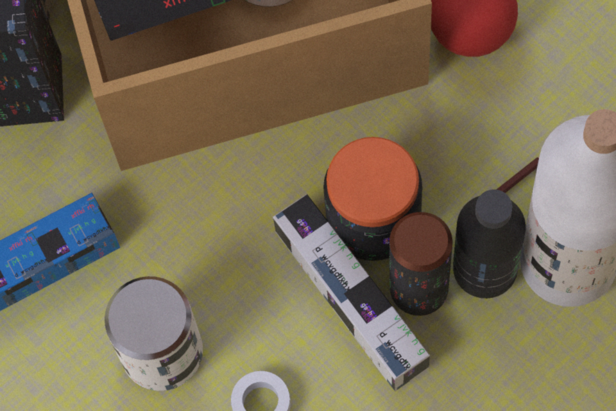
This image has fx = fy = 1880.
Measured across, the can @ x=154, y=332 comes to 0.2 feet.
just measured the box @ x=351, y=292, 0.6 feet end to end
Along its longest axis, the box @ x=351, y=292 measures 0.6 feet.
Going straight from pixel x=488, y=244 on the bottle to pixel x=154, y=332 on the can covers 0.9 feet.
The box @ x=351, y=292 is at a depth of 5.2 feet.
